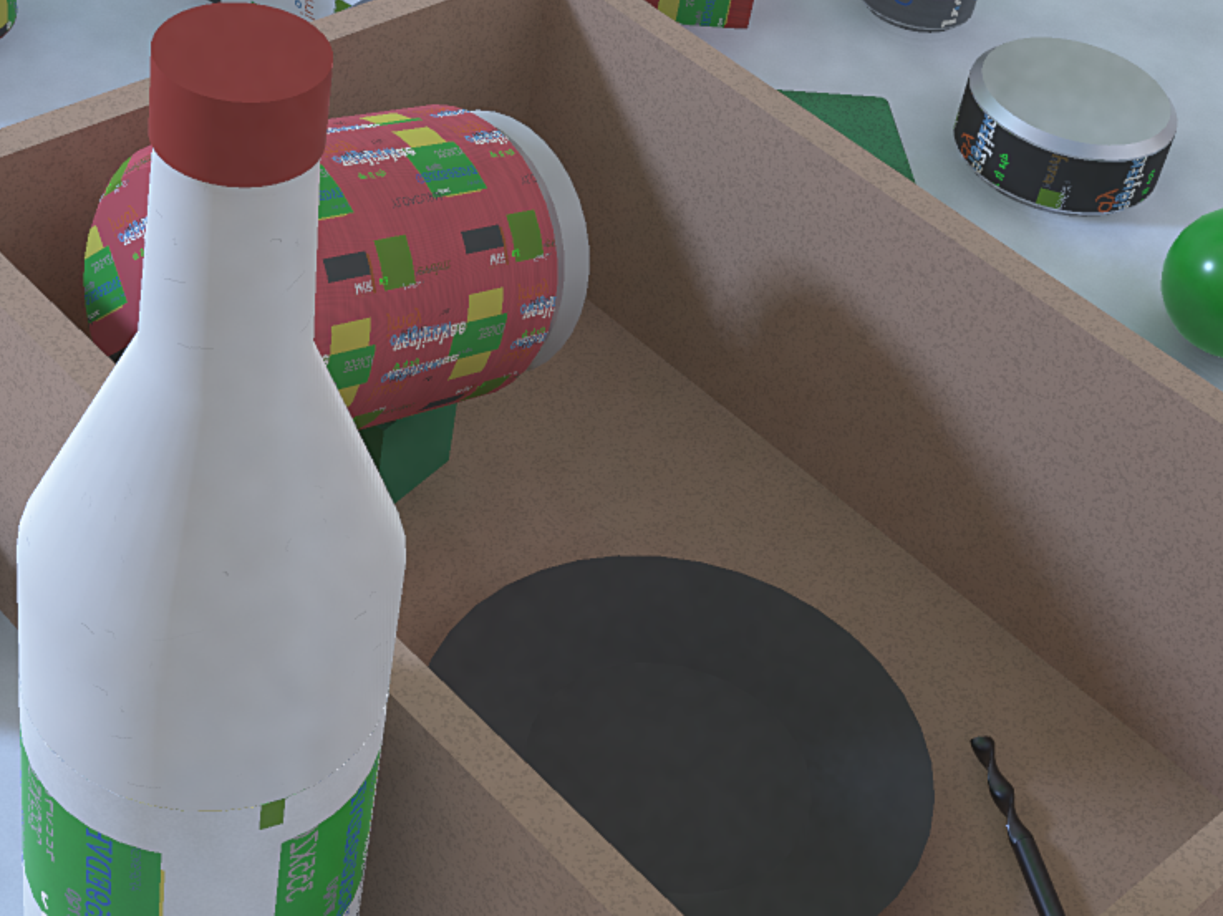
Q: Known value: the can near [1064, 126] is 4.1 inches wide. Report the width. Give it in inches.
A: Based on your figure, 4.1 inches.
